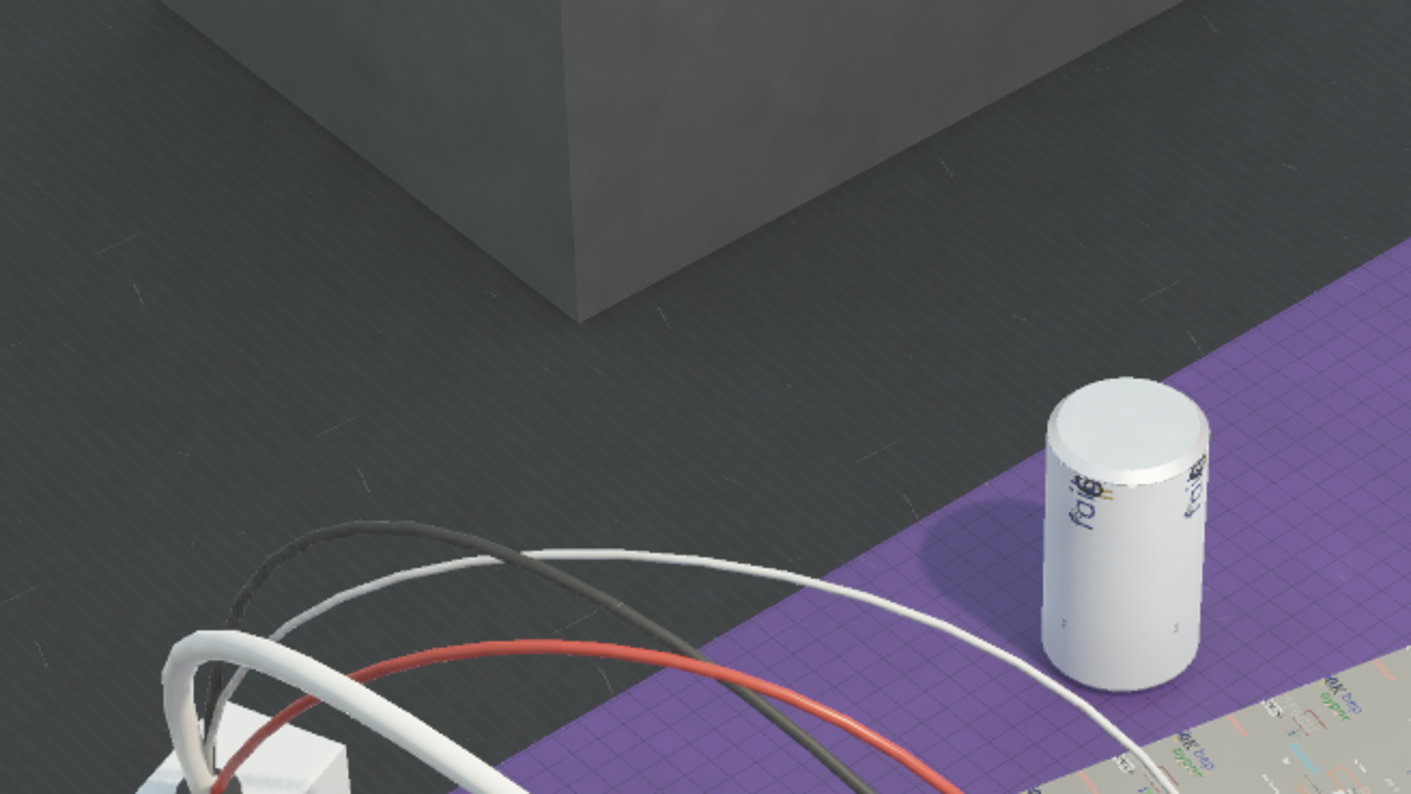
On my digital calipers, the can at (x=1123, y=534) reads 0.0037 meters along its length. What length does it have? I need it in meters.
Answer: That 0.0037 meters doesn't fit this picture. I'd estimate 0.13 meters.
